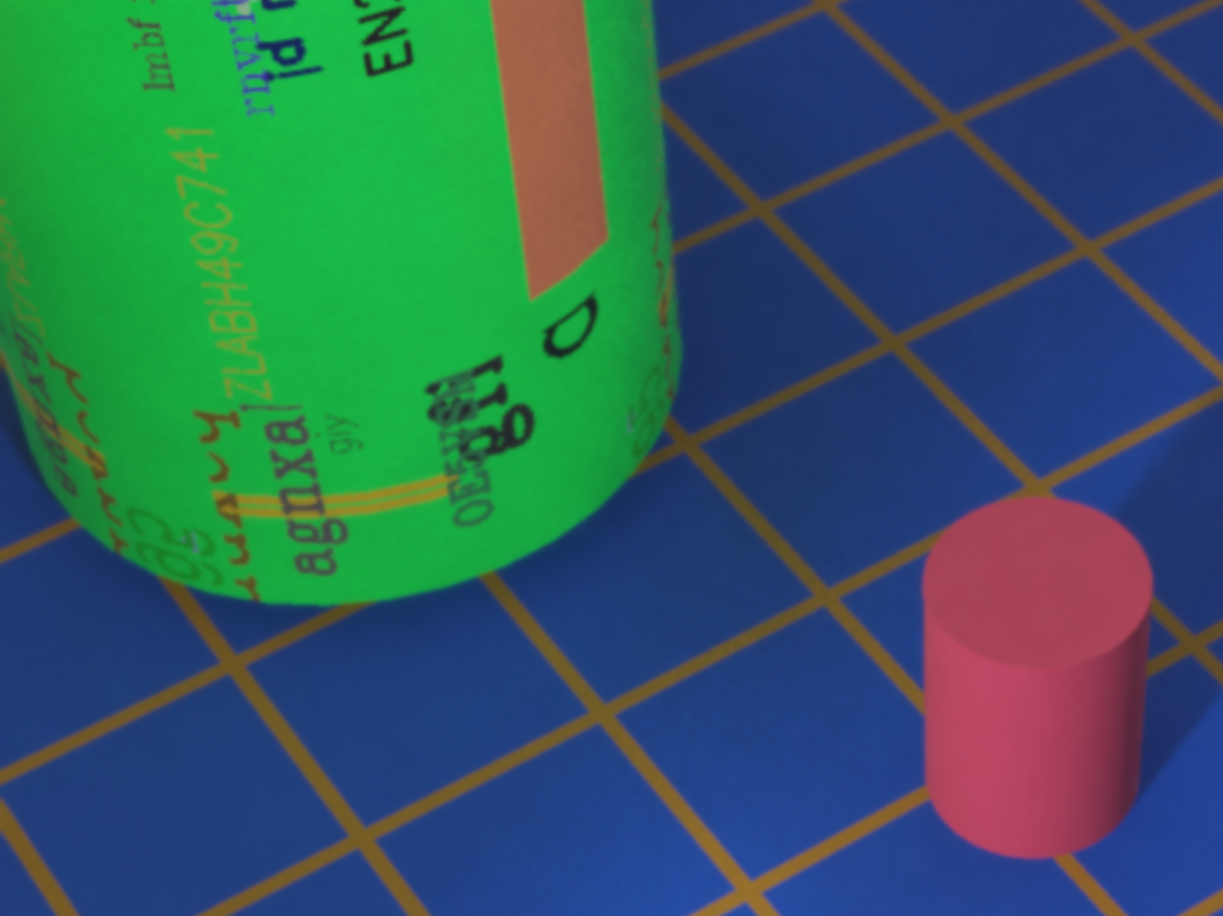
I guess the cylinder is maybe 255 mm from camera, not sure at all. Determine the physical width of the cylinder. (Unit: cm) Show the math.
Distance from the camera ≈ 28.8 cm
Endpoints: (925, 678), (1145, 678)
Size in pixels = 1145 - 925 = 220 px
Focal length ≈ 3270 px
True size = distance from the camera × size in pixels / focal length = 28.8 × 220 / 3270 = 1.9 cm
